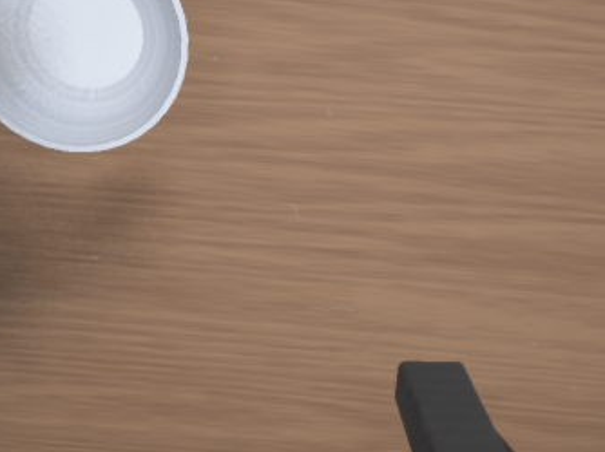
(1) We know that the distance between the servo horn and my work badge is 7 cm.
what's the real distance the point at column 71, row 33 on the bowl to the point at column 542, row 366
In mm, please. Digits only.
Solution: 348
